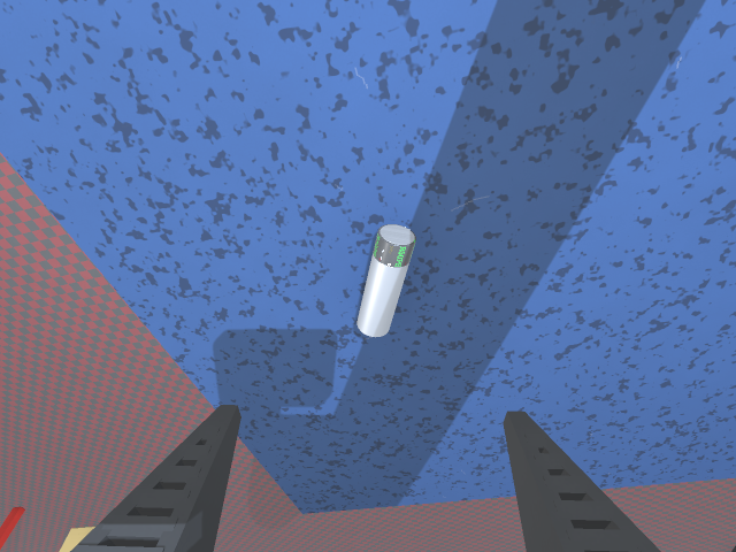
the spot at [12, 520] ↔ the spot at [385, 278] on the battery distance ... 2579 mm
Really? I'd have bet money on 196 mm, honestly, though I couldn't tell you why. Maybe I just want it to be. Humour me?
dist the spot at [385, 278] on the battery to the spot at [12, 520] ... 2579 mm
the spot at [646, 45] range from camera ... 176 mm
